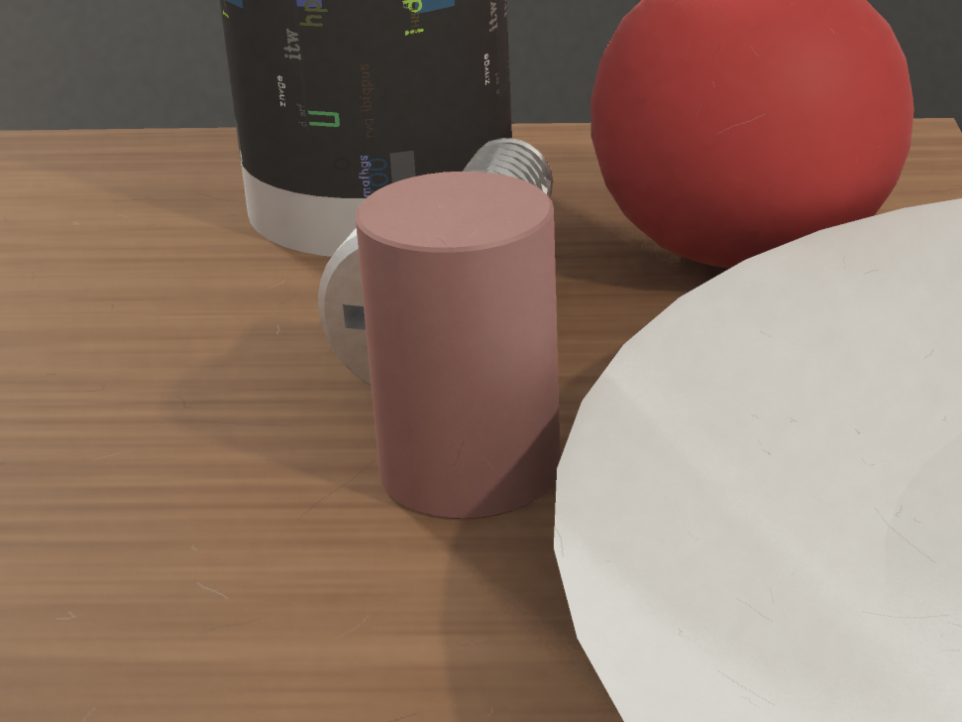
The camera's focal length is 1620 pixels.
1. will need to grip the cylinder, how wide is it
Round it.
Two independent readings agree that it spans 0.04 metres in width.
0.04 metres
